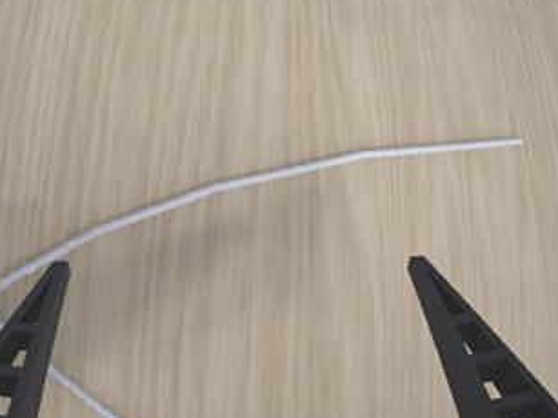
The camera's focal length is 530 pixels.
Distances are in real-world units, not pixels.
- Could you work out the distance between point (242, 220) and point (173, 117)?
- 45 mm
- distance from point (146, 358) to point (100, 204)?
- 54 mm
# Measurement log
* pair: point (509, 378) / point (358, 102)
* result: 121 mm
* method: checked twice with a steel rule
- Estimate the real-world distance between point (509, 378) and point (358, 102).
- 121 mm
